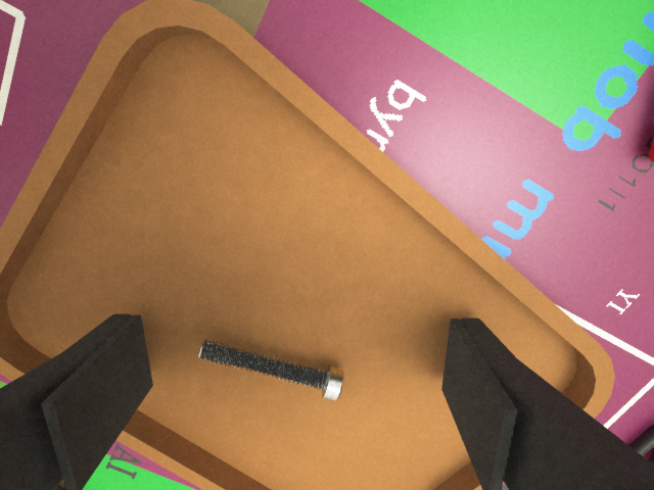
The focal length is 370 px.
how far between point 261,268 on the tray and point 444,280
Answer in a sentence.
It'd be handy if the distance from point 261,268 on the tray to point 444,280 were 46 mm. The distance from point 261,268 on the tray to point 444,280 is 51 mm.
